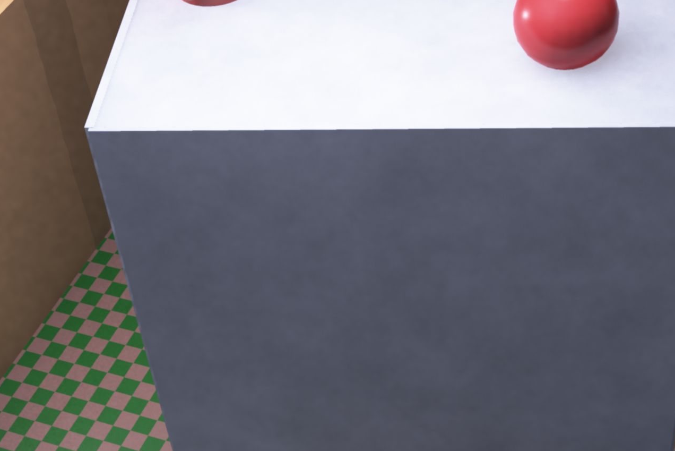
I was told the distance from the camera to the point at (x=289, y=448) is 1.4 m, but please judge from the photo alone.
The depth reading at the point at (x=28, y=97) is 1.422 m.
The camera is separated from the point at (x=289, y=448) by 1.185 m.
